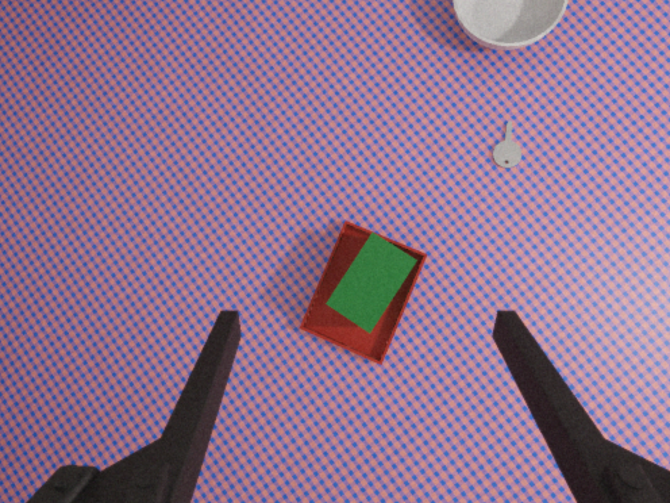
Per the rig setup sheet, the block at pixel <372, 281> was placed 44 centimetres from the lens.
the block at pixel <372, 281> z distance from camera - 44 centimetres
